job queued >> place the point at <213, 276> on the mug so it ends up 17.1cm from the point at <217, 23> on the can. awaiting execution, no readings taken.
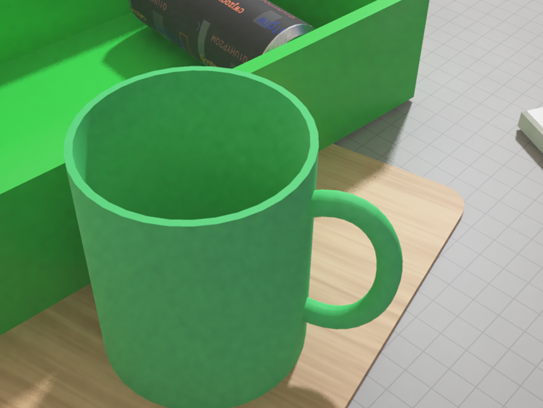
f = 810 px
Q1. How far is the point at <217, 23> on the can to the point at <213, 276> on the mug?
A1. Around 22.9cm.

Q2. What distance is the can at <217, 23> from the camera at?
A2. Estimated at 46.6cm.

